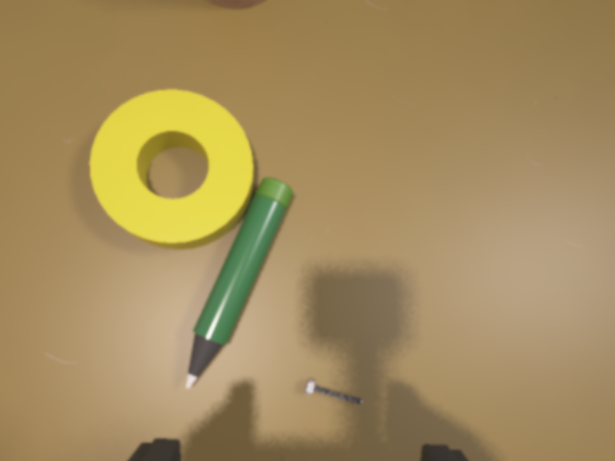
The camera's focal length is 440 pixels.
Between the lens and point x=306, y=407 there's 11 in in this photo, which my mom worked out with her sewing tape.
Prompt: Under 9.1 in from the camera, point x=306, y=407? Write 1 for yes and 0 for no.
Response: 0

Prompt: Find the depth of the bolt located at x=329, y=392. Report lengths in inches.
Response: 10.9

